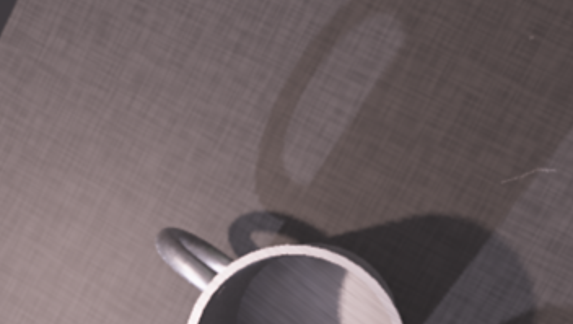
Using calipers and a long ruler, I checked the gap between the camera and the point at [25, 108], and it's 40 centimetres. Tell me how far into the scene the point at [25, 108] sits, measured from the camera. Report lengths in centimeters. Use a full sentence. Measured from the camera, the point at [25, 108] is 40 centimetres away.
